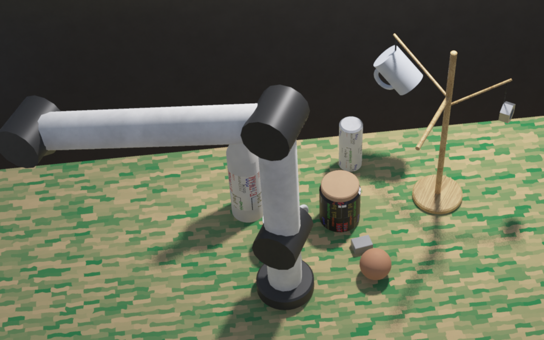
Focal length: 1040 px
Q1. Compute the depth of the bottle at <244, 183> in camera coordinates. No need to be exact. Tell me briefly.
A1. Around 2.2m.

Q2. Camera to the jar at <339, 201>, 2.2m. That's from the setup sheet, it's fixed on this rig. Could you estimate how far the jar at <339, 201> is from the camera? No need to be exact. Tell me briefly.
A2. 2.2m from the camera.

